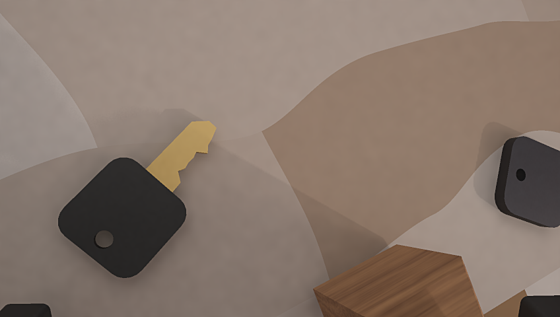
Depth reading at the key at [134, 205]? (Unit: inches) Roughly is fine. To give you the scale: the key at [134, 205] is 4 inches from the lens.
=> 4
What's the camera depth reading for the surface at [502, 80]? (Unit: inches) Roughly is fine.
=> 6
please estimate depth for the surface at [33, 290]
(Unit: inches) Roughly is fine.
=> 4
